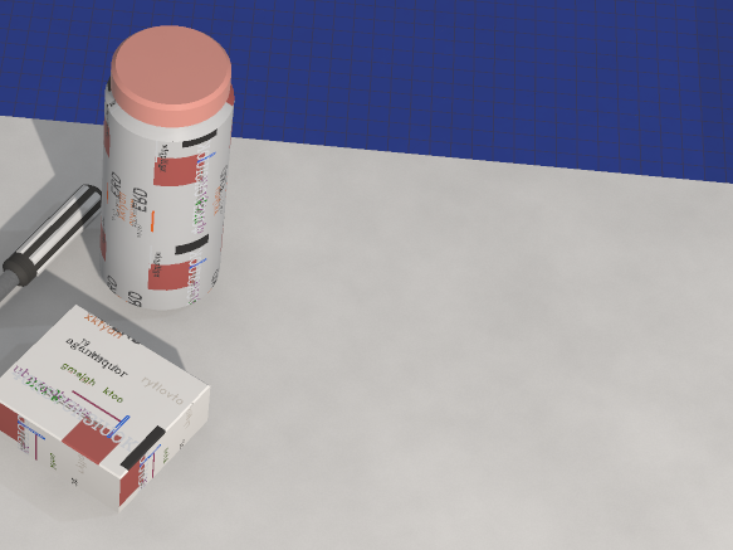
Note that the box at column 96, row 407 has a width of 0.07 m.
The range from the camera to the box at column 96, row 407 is 1 m.
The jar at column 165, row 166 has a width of 0.05 m.
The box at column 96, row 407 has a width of 0.07 m.
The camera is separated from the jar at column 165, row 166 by 0.99 m.
